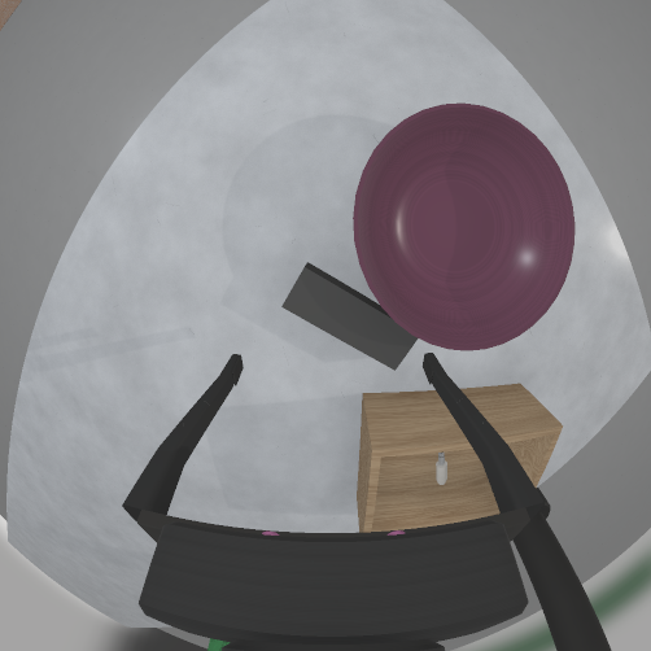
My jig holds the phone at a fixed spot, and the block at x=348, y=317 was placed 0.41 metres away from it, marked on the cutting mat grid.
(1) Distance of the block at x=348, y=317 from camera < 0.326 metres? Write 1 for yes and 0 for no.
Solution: 0
